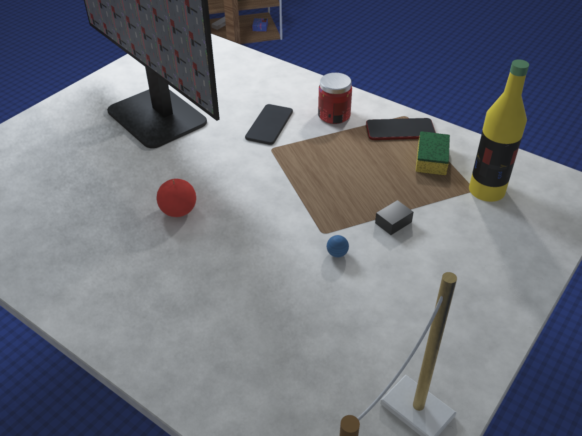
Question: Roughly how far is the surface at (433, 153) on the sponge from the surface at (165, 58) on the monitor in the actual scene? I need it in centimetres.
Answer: 61.3 cm.

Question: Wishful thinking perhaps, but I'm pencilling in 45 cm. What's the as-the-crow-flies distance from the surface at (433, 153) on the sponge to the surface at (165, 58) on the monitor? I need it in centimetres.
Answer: 61.3 cm.

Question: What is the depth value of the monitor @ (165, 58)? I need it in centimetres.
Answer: 138.1 cm.

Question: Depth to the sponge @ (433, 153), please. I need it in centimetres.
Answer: 140.2 cm.

